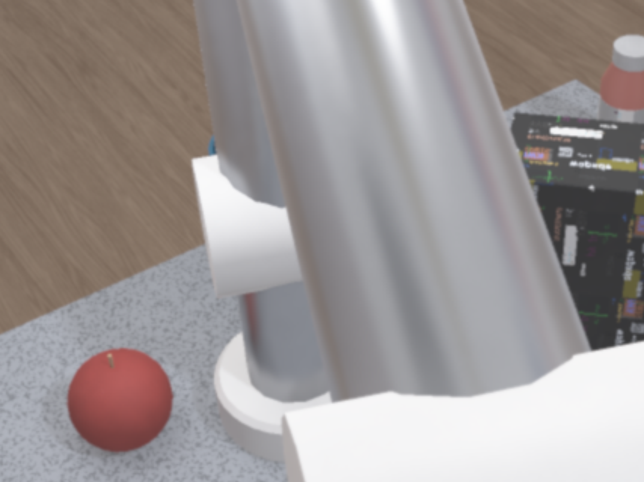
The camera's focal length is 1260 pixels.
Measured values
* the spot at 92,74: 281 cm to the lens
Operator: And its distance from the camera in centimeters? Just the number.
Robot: 281
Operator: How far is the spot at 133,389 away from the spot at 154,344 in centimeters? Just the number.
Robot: 10.8
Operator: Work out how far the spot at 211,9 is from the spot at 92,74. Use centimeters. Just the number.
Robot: 224.4
